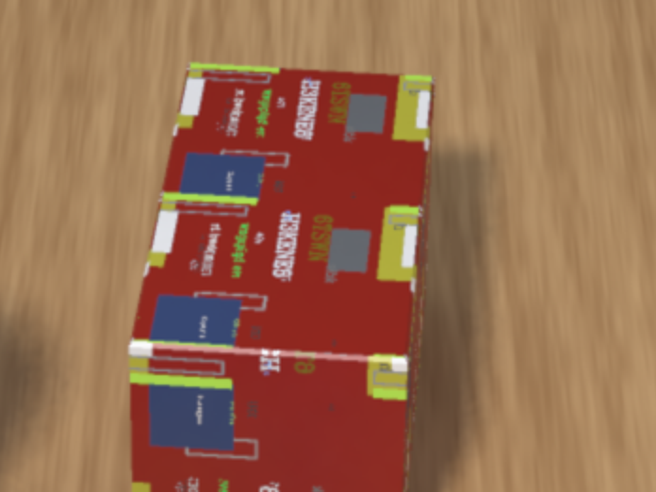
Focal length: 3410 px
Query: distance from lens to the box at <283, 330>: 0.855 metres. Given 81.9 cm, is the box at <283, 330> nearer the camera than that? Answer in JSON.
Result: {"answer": false}
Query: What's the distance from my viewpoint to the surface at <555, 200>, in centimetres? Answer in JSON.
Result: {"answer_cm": 104.3}
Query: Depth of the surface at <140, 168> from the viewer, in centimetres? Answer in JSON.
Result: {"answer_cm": 105.3}
